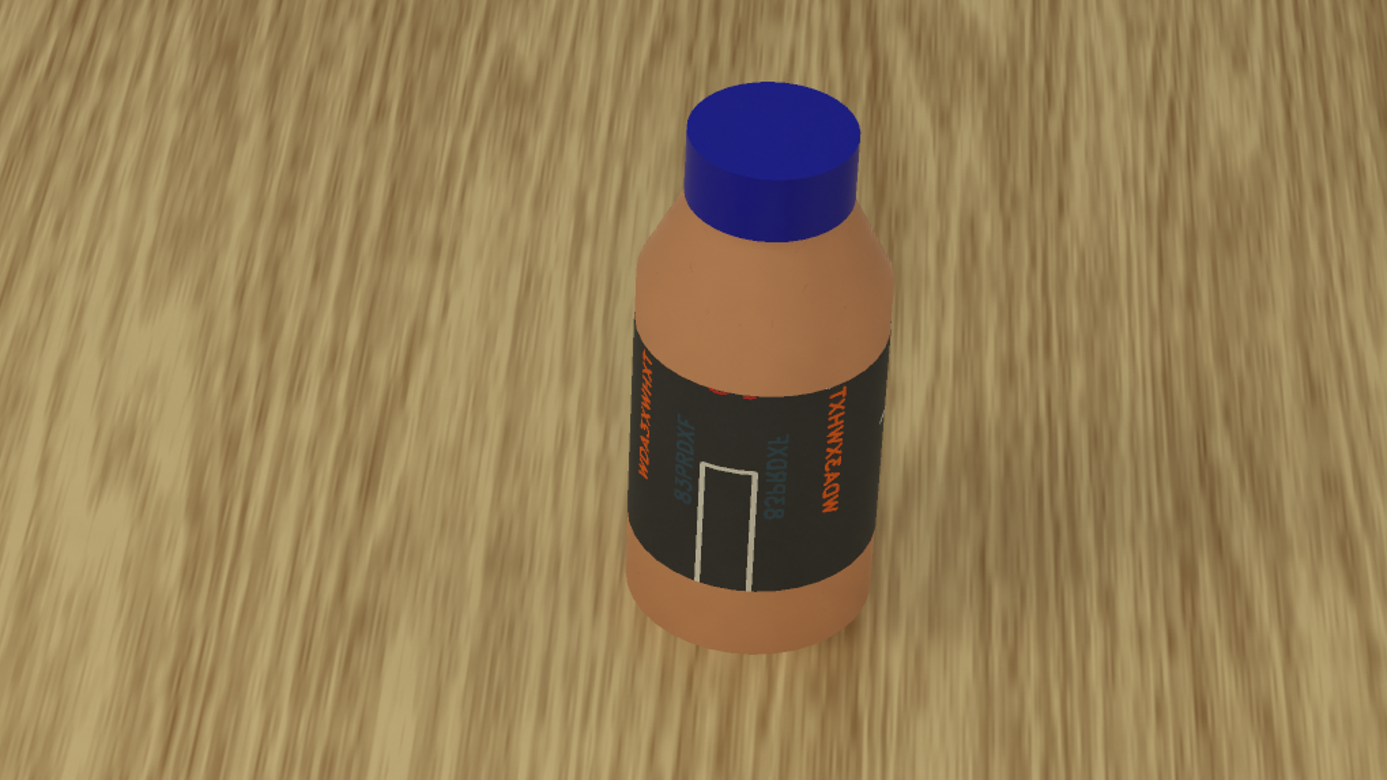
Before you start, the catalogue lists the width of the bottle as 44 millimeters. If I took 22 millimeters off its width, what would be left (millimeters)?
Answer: 22
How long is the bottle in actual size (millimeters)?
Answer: 105
